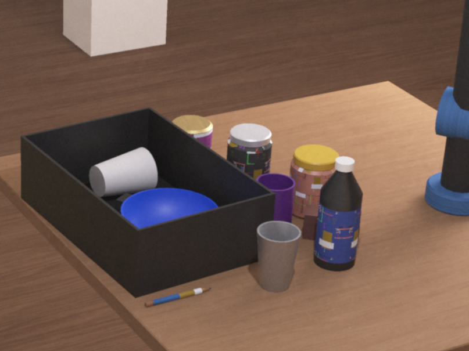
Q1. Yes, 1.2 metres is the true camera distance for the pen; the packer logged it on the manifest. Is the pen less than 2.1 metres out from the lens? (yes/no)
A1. Yes

